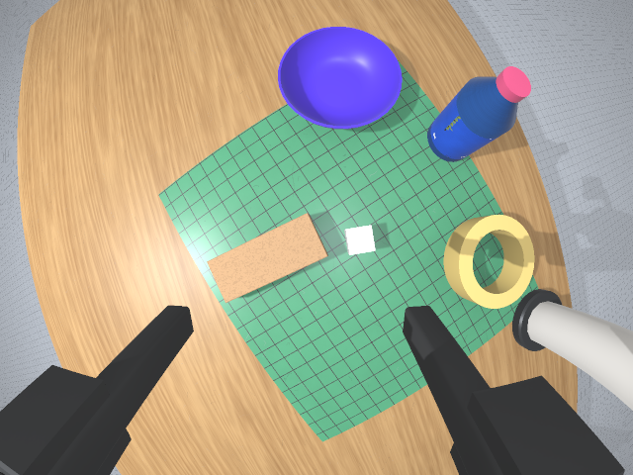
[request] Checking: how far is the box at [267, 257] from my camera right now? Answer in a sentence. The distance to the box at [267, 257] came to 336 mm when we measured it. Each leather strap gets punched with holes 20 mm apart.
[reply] The z-distance from the camera to the box at [267, 257] is 336 mm.
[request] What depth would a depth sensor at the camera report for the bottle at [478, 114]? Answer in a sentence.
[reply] Relative to the camera, the bottle at [478, 114] sits at a depth of 237 mm.
